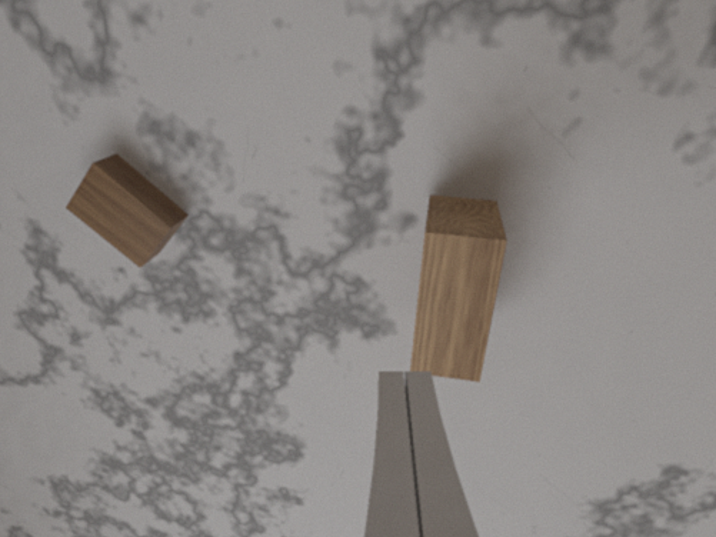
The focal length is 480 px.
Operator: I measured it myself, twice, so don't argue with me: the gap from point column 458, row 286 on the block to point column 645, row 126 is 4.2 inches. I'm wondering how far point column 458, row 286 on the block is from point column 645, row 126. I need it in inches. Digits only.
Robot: 4.2
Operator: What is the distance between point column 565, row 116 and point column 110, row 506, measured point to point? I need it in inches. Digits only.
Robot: 17.2
